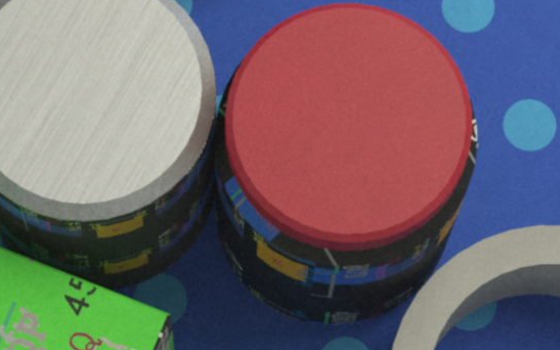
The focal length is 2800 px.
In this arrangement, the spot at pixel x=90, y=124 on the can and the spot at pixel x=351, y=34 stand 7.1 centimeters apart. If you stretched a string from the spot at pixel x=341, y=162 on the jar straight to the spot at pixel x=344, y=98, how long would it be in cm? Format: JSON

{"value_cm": 1.7}

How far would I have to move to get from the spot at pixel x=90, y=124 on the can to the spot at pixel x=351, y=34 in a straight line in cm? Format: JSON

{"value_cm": 7.1}

